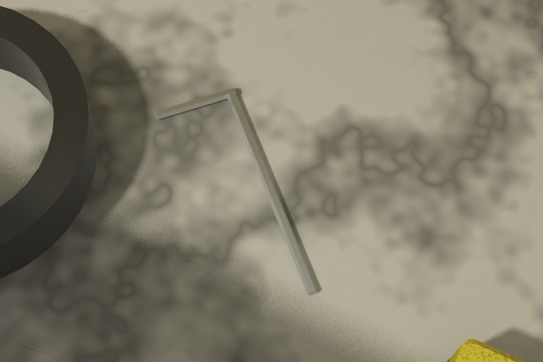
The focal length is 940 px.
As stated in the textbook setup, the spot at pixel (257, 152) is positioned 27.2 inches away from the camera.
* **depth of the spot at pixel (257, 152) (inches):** 27.2
